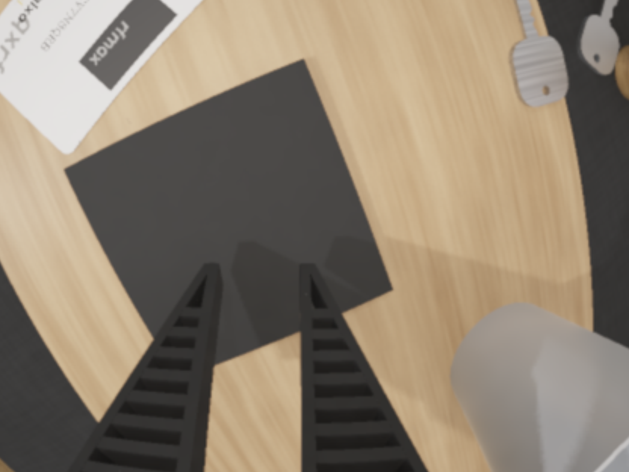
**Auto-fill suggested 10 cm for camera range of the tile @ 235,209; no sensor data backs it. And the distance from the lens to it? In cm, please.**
~13.7 cm.

